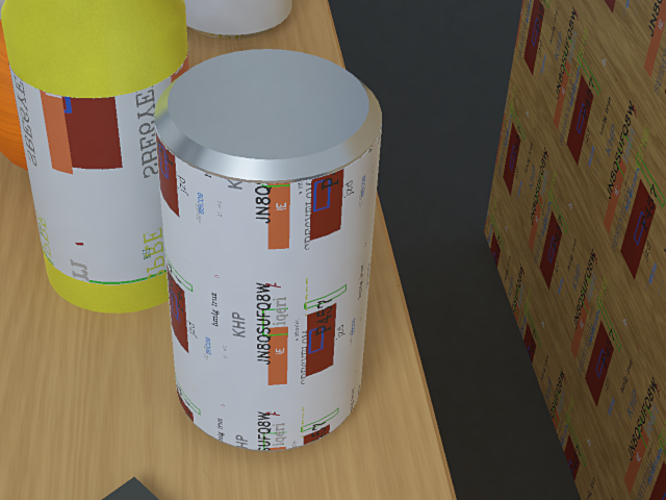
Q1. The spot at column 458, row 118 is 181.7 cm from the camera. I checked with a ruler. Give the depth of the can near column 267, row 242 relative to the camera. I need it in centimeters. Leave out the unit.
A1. 30.3

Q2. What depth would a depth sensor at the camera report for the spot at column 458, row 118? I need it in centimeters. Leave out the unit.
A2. 181.7

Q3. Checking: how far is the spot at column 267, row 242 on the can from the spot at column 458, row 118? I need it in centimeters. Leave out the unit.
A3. 154.6

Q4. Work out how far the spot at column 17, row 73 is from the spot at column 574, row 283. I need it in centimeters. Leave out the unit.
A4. 93.9

